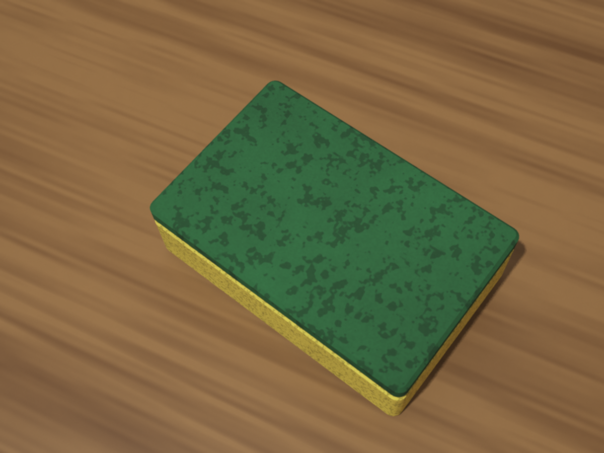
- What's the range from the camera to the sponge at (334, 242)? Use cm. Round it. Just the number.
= 21
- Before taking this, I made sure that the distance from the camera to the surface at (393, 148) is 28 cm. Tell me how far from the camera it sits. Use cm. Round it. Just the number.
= 28
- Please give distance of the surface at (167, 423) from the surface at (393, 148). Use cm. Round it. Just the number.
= 12
